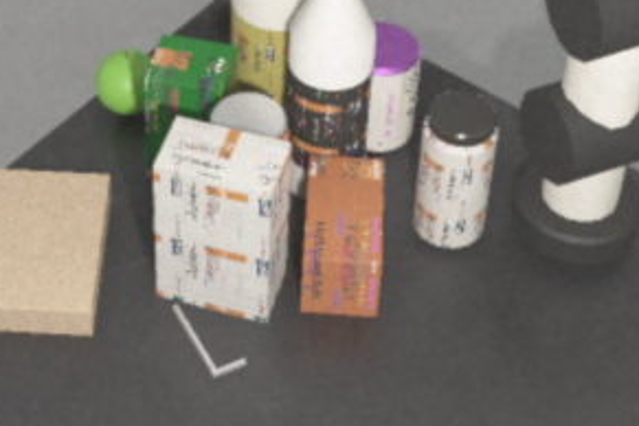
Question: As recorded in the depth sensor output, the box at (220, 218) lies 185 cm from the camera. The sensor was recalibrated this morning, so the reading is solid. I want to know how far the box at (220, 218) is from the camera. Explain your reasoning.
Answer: Distance ≈ 185.0 cm (from the question)
There's nothing to calculate: the depth is 185.0 cm.
